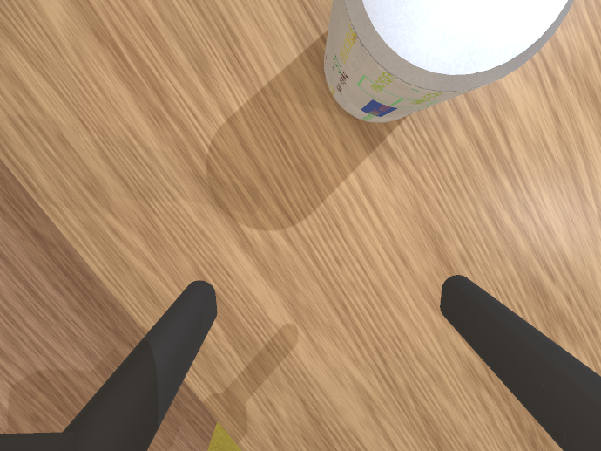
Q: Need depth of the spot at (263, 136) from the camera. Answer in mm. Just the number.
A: 204
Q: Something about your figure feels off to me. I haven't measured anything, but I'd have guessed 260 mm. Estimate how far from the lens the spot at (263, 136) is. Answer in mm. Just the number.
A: 204
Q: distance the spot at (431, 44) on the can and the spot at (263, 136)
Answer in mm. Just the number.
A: 132
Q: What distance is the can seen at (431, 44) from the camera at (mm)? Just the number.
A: 90
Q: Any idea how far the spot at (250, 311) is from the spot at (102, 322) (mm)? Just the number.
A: 406
